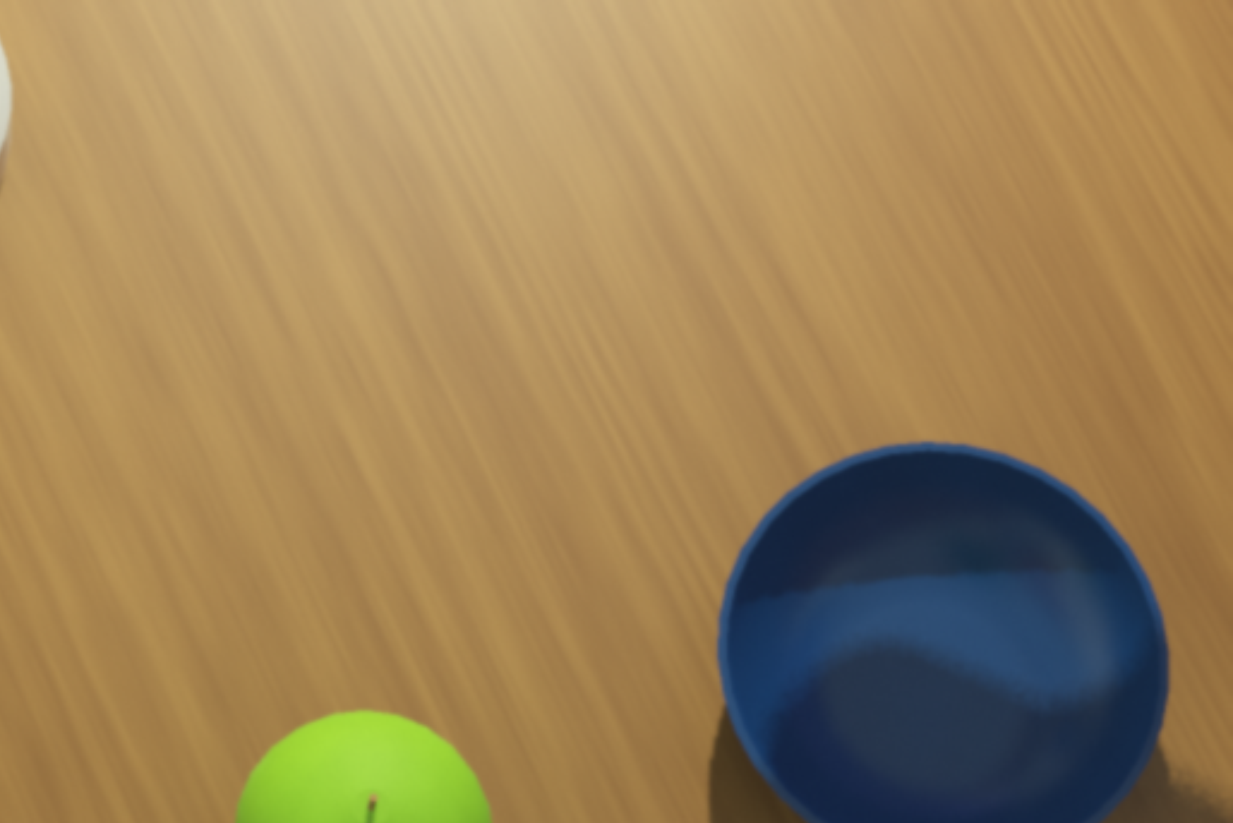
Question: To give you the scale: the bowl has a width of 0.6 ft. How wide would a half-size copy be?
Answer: 0.3 ft

